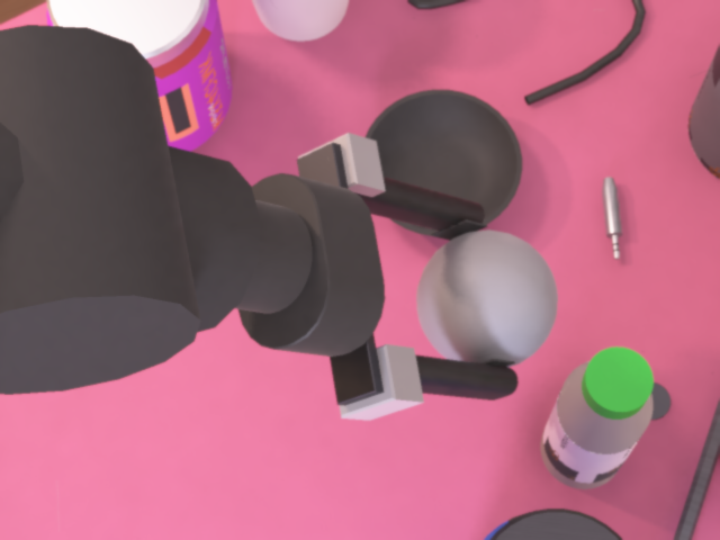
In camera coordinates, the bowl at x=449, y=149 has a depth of 33.1 inches.
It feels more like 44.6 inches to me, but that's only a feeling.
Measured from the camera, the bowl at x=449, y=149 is 33.1 inches away.
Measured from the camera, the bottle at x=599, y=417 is 26.7 inches away.
